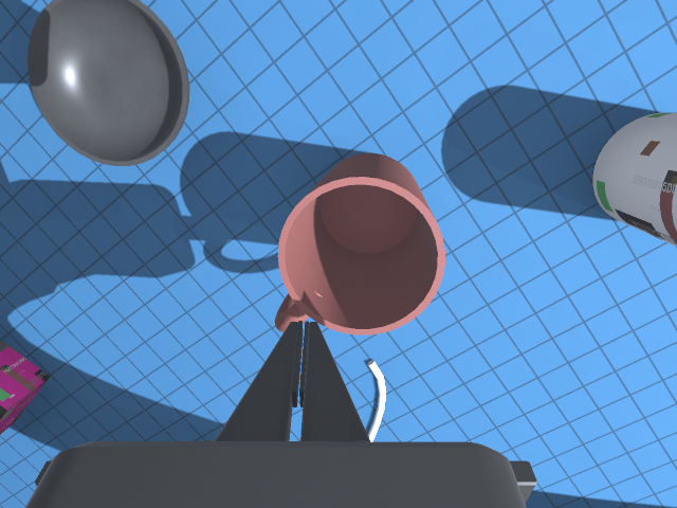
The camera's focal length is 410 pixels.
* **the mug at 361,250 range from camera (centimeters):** 28.2
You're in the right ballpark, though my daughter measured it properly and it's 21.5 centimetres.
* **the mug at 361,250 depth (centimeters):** 21.5
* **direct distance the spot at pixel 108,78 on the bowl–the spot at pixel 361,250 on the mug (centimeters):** 14.9
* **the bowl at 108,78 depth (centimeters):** 20.1
